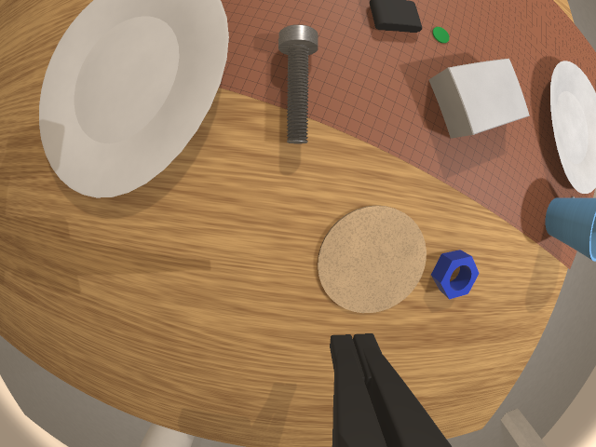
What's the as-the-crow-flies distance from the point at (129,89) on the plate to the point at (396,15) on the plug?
24.3cm or so.
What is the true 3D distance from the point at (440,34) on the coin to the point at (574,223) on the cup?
23.2cm or so.
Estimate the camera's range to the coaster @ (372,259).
That's 21.4cm.
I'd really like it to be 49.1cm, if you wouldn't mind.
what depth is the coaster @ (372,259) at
I'd estimate 21.4cm.
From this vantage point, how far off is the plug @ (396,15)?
I'd estimate 16.1cm.
